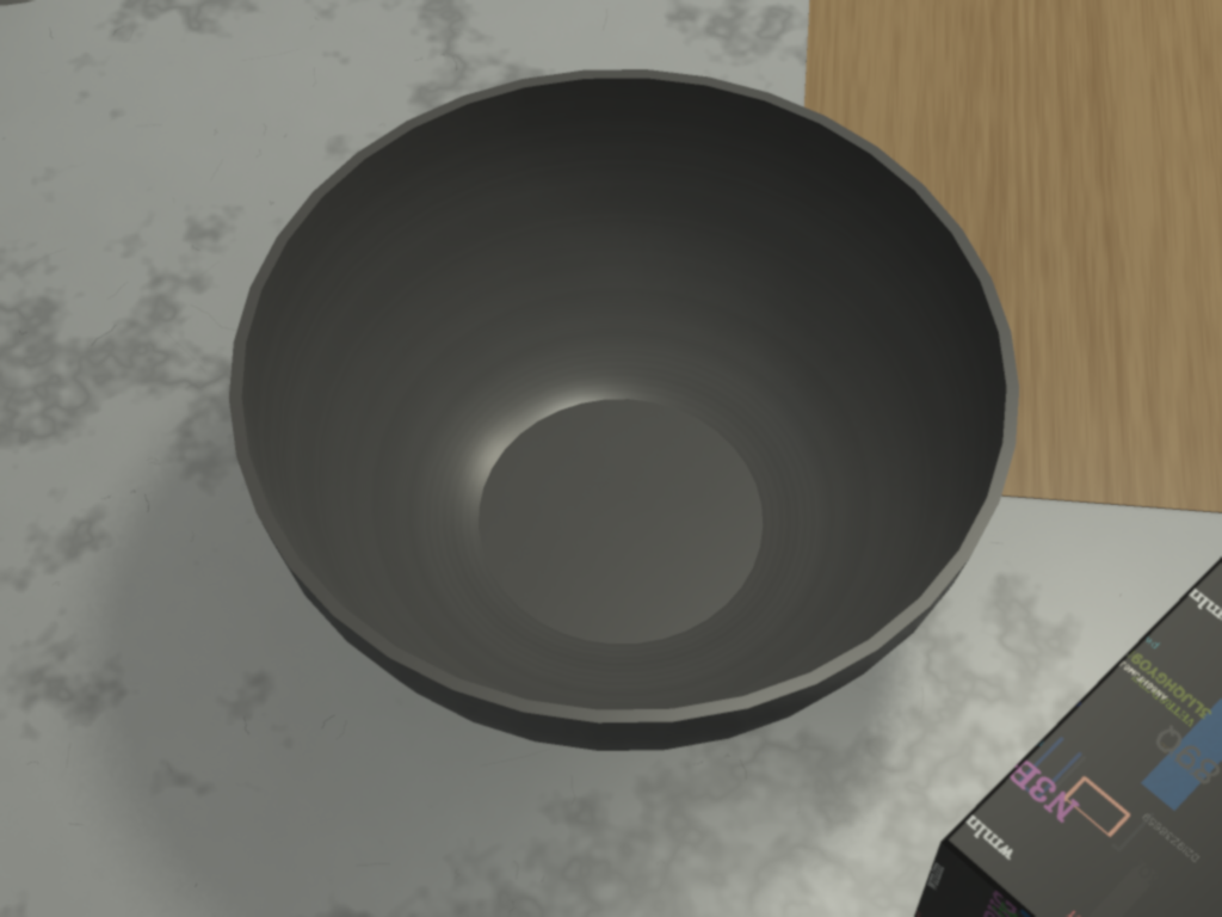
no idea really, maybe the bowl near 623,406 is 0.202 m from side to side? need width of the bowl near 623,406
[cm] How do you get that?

Distance from the camera: about 51.6 cm
Edges: (305, 595), (945, 211)
Size in the image = sqrt((945 - 305)^2 + (595 - 211)^2) = 746 px
Focal length: about 2190 px
Real size = distance from the camera * size in the image / focal length = 51.6 * 746 / 2190 = 17.6 cm
